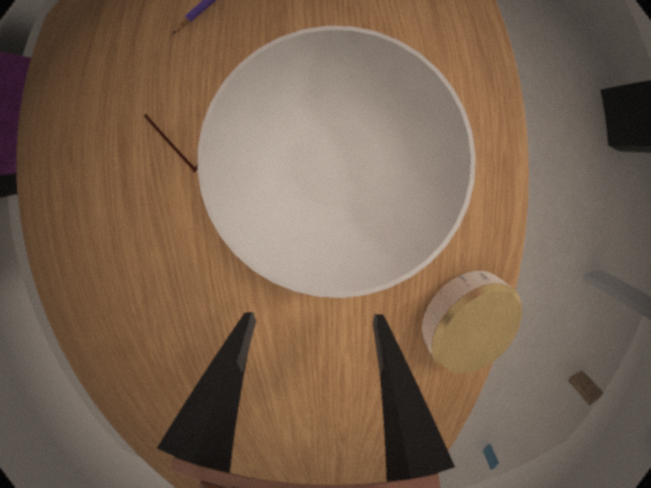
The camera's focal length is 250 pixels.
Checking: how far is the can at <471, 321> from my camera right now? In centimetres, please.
14.8cm.
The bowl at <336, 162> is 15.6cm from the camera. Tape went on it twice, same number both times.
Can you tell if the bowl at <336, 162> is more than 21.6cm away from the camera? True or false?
False.
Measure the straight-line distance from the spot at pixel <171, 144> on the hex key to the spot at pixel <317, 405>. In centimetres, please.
28.1cm.
